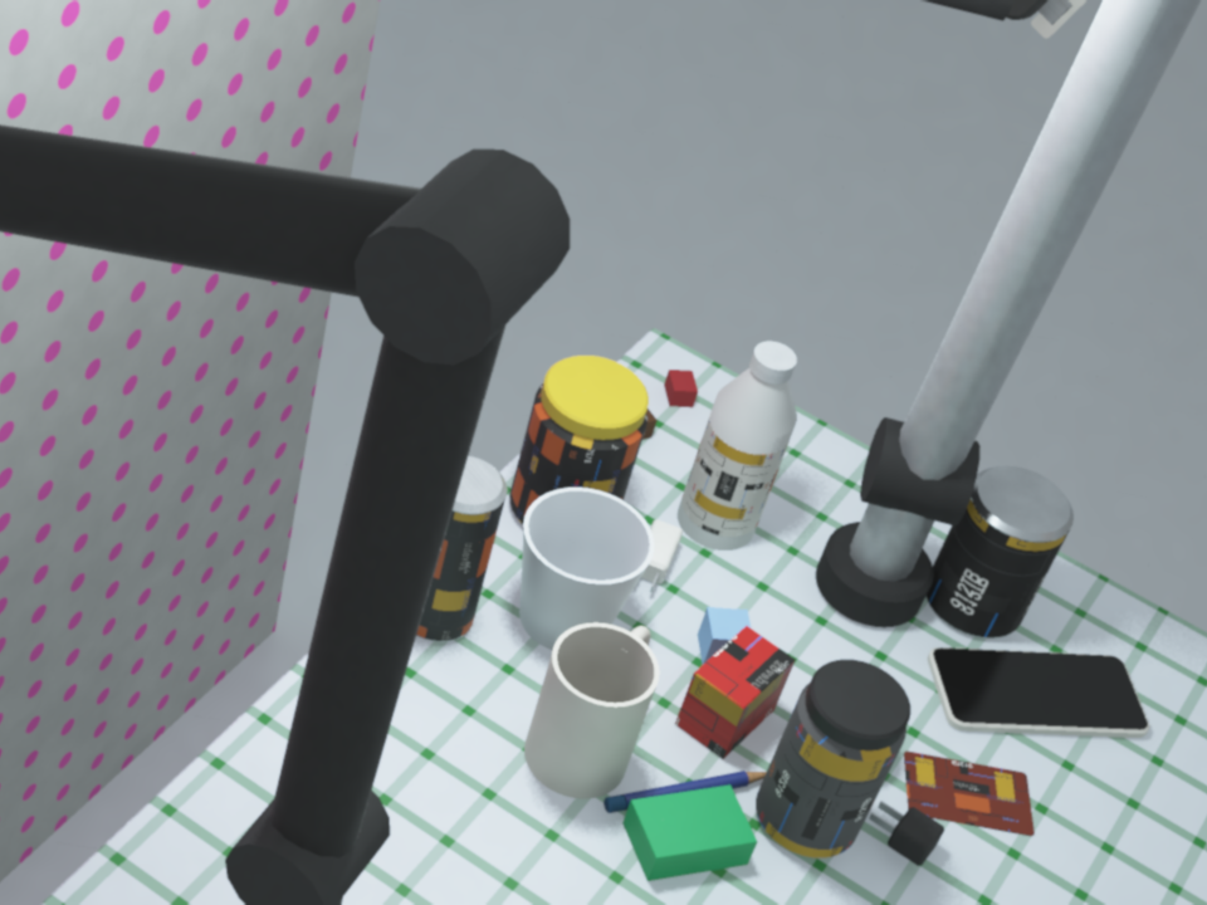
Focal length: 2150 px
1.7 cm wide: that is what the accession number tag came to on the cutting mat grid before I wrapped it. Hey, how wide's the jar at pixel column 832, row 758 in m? 0.07
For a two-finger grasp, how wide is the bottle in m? 0.06
